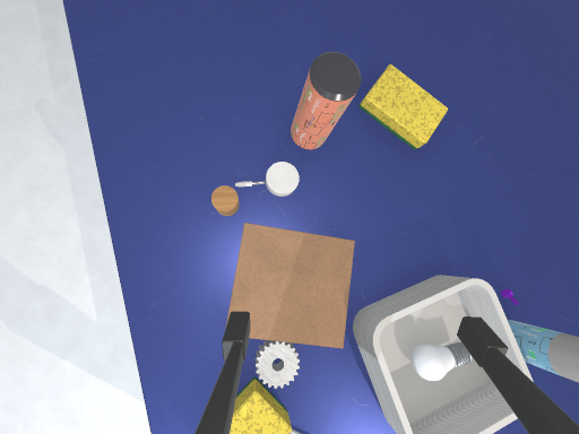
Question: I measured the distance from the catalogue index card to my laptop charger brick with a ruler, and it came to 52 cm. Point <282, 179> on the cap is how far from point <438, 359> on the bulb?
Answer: The distance is about 30 cm.

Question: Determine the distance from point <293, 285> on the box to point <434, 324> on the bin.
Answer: Roughly 21.5 cm.

